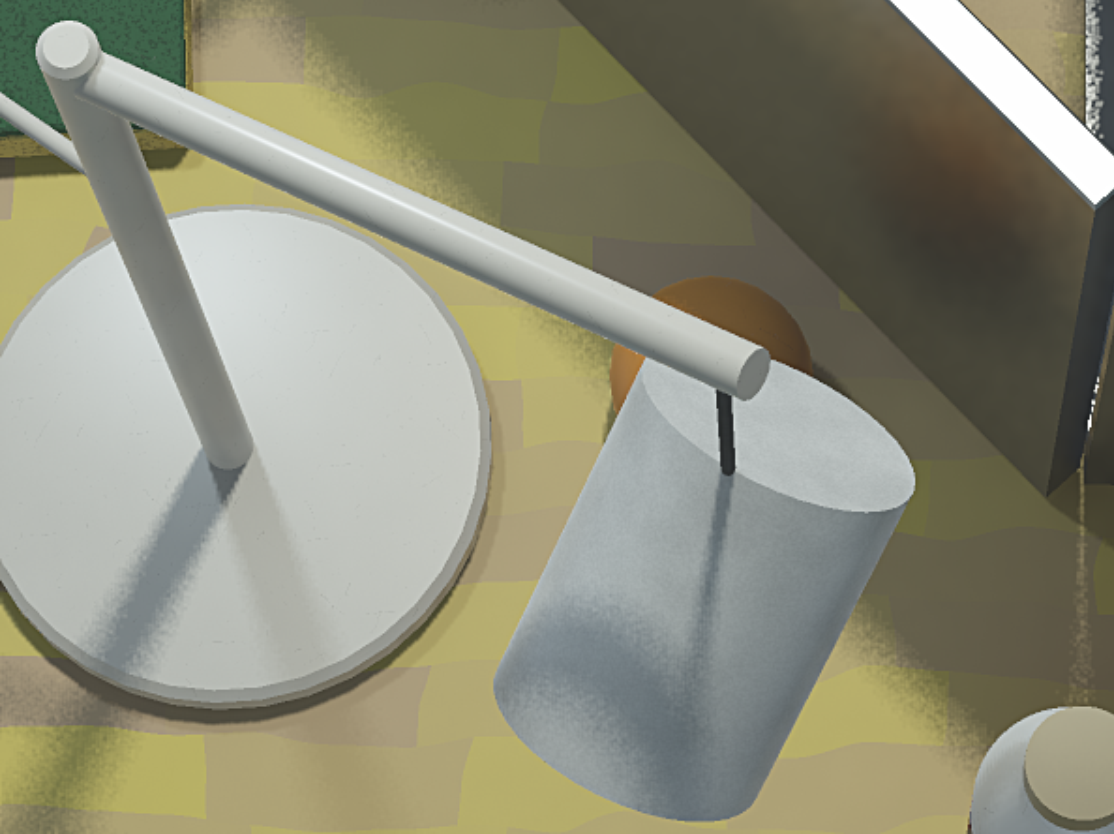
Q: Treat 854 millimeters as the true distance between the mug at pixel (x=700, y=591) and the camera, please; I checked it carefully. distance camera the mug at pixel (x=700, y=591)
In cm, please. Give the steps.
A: Distance: about 85.4 cm (your figure)
No estimate is needed, so the answer is 85.4 cm.
